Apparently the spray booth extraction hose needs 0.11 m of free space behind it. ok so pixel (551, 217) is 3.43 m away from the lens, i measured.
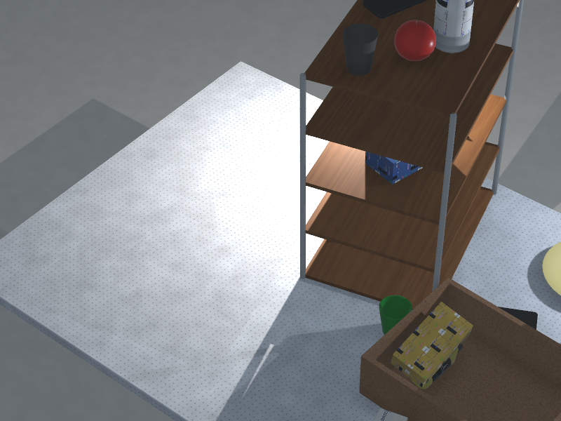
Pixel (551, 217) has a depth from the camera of 3.43 m.
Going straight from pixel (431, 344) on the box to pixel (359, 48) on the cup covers 0.71 m.
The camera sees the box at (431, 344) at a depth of 2.96 m.
